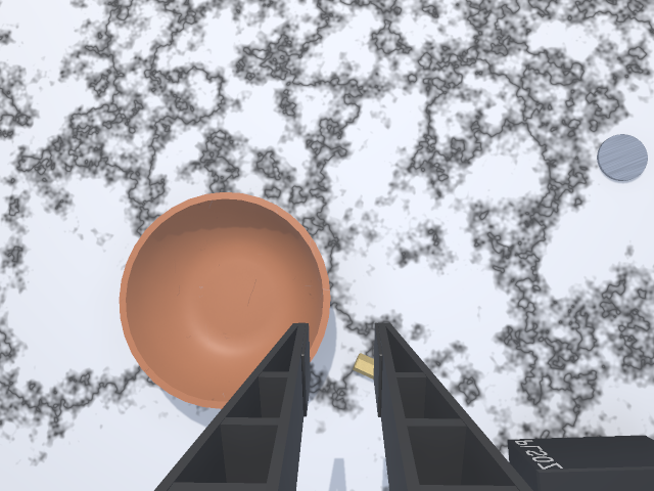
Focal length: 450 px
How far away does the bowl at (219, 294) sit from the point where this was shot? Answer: It's 8.6 inches away.
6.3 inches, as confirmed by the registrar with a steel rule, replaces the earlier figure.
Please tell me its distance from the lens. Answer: It's 6.3 inches away.
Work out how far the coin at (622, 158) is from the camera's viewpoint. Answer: Depth: 6.1 inches.
